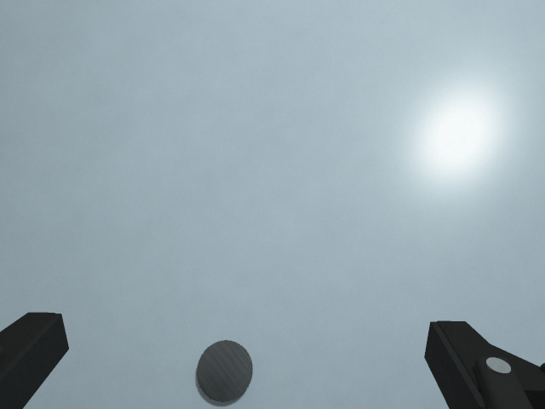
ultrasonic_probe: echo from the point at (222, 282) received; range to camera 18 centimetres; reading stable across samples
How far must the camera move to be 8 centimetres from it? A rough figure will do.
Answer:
10 centimetres
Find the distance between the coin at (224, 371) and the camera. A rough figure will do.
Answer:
~16 centimetres
